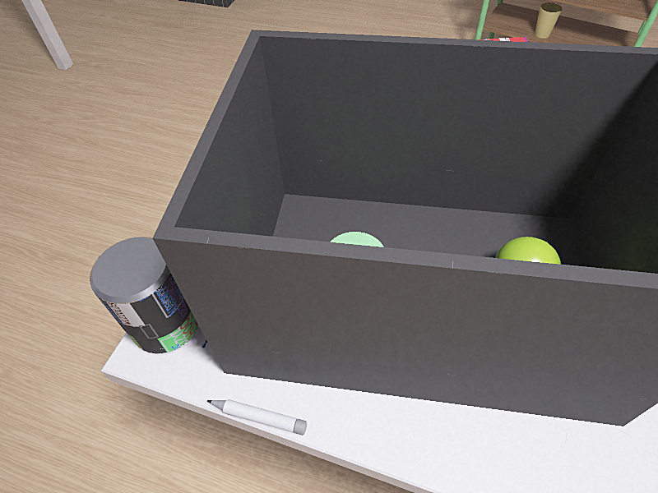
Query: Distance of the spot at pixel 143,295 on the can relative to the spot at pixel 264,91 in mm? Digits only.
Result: 234
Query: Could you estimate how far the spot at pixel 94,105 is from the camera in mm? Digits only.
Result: 1890
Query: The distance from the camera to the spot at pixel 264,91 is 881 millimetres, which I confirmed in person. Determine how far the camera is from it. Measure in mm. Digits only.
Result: 881
